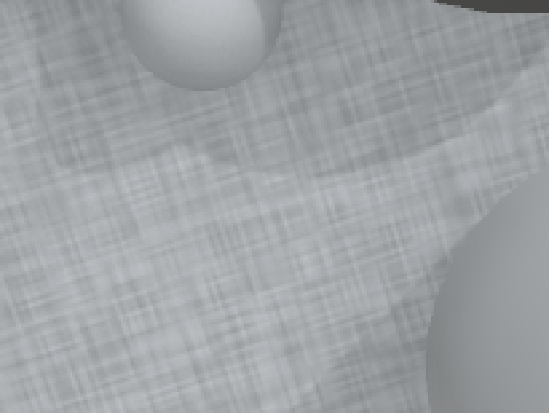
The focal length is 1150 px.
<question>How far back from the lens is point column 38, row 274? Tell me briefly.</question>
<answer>Around 229 millimetres.</answer>
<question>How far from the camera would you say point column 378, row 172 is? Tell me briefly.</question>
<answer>Around 225 millimetres.</answer>
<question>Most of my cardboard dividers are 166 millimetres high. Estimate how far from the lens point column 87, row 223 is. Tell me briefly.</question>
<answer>227 millimetres, roughly.</answer>
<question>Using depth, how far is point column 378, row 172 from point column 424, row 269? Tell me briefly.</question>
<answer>Around 22 millimetres.</answer>
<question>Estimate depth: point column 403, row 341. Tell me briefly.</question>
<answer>Estimated at 231 millimetres.</answer>
